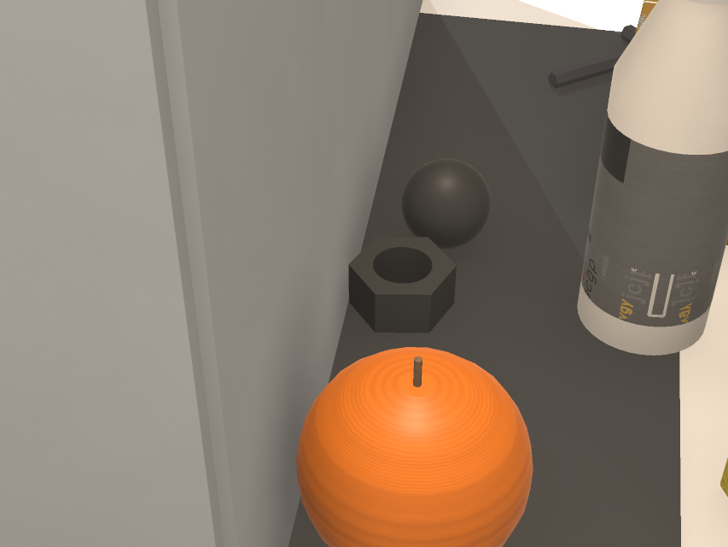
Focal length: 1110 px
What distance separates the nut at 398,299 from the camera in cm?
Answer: 44.4 cm
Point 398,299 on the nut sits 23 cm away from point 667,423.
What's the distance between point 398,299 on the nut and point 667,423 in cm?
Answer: 23 cm
